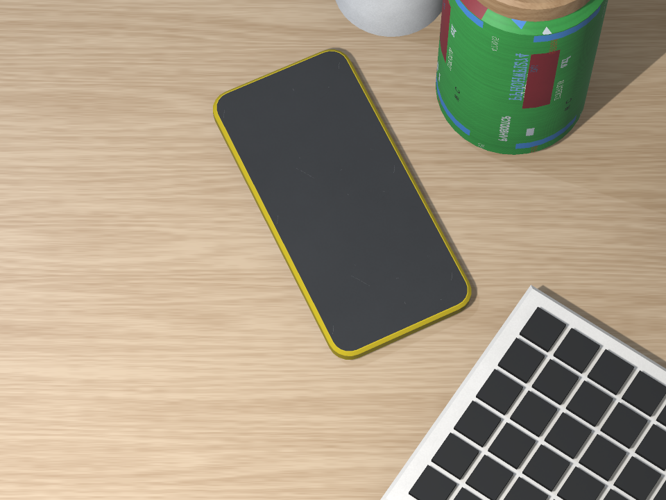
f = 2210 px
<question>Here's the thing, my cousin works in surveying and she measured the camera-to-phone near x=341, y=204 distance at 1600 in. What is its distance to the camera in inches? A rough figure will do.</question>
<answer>It looks closer to 43 in, so I'd double-check that 1600 in.</answer>
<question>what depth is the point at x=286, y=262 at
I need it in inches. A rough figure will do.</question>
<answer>approximately 42 in</answer>
